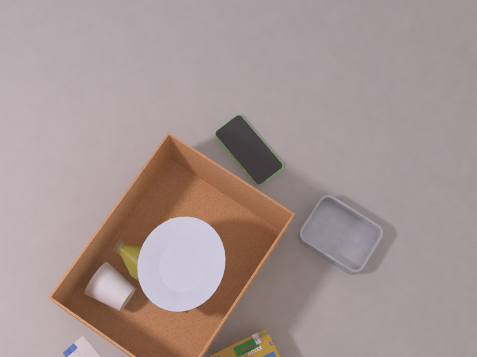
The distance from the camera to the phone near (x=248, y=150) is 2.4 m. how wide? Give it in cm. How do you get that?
Depth = 240.0 cm (your figure)
Opposite edges: (235, 161), (261, 139)
Size in the image = √((261 - 235)² + (161 - 139)²) = 34 px
Focal length ≈ 820 px
Actual size = depth × size in the image / focal length = 240.0 × 34 / 820 = 10.0 cm
